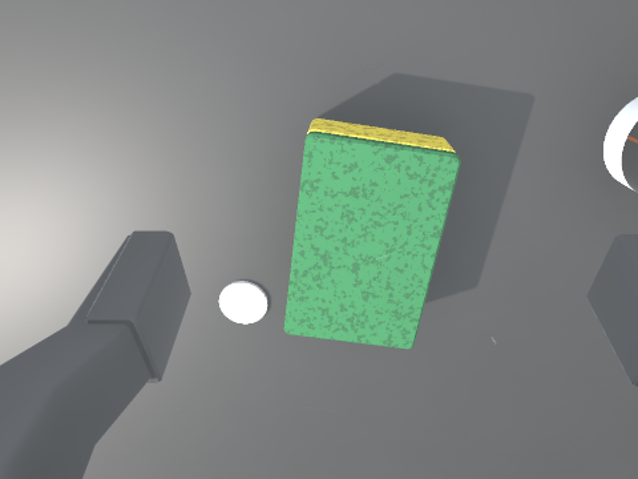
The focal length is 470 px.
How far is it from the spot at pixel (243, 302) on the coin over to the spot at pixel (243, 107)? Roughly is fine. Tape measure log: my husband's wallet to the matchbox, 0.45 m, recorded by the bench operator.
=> 0.09 m
